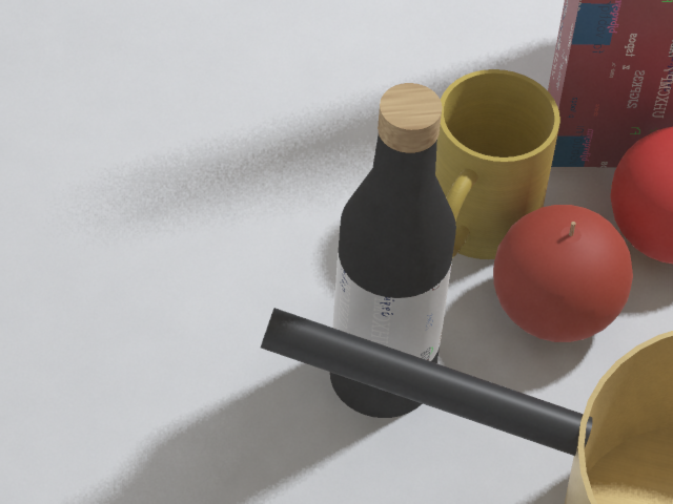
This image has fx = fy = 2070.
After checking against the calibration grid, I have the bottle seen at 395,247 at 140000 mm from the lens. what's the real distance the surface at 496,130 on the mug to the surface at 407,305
201 mm.
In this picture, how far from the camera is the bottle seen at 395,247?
Roughly 1040 mm. The 140000 mm figure must have the wrong number or unit.
